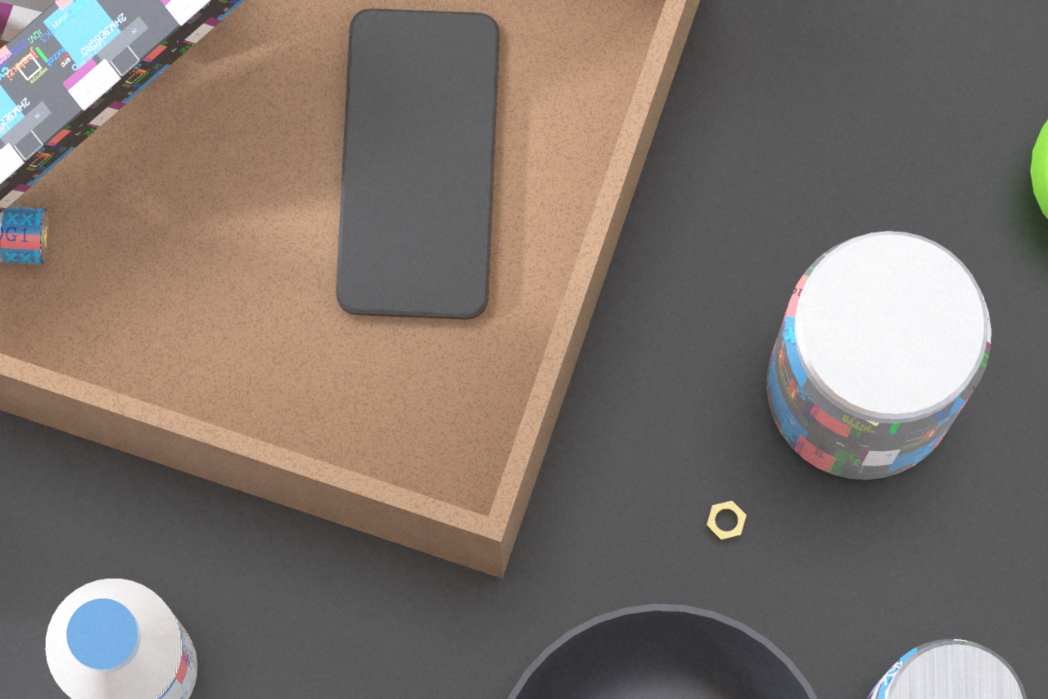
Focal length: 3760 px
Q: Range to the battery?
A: The battery sits about 171 cm away.
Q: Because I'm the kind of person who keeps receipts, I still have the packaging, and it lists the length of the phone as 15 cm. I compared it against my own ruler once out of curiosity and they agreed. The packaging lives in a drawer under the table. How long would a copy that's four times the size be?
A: Going by the figure you gave, it's 60 cm.
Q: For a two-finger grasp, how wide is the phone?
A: 7 cm wide.
